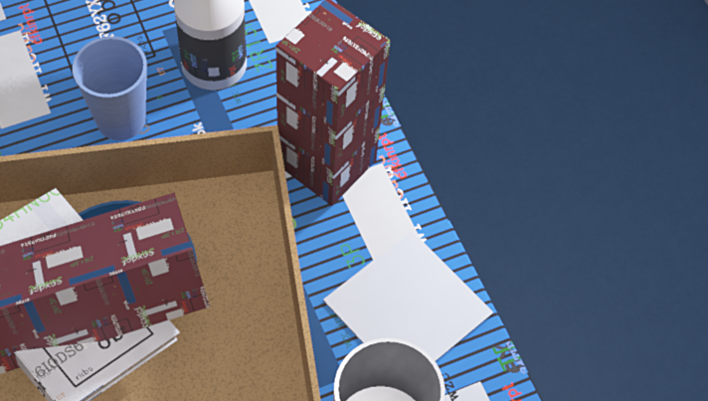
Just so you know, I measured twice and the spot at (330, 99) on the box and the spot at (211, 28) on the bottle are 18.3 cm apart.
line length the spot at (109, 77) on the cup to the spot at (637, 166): 134.4 cm
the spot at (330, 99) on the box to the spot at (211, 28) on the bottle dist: 18.3 cm
